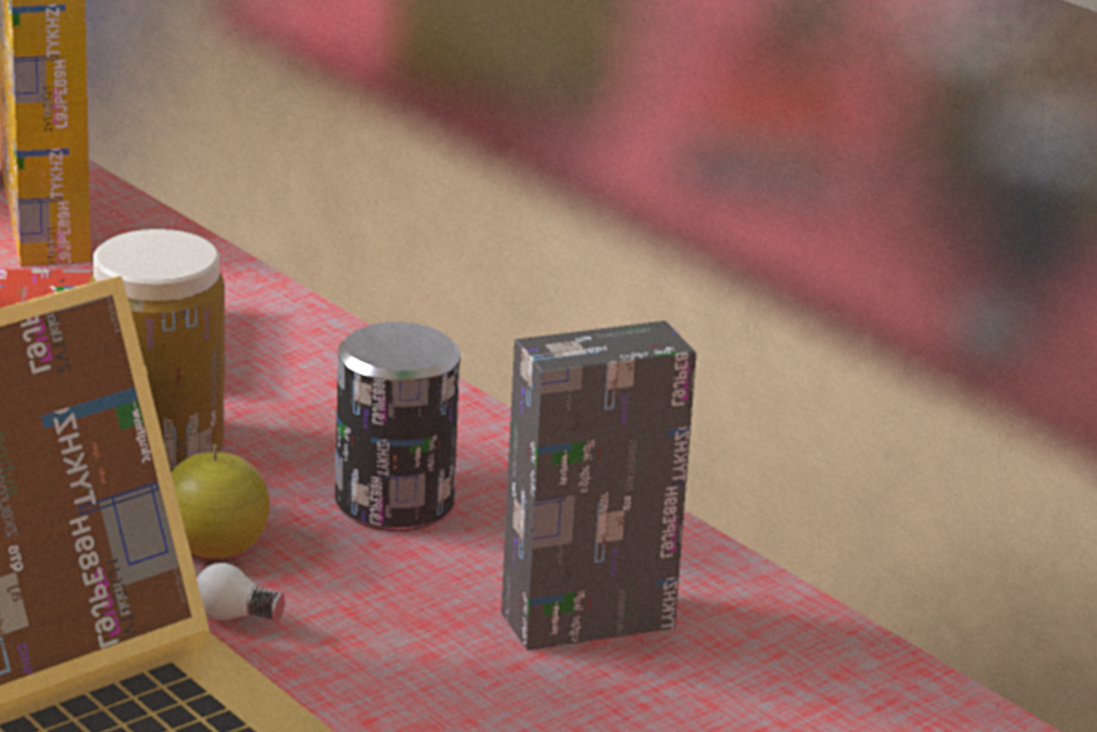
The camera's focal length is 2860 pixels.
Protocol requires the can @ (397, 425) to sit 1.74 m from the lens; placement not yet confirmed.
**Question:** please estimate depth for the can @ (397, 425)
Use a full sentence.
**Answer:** In camera coordinates, the can @ (397, 425) has a depth of 1.71 m.

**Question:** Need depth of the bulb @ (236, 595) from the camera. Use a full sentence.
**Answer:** In camera coordinates, the bulb @ (236, 595) has a depth of 1.63 m.

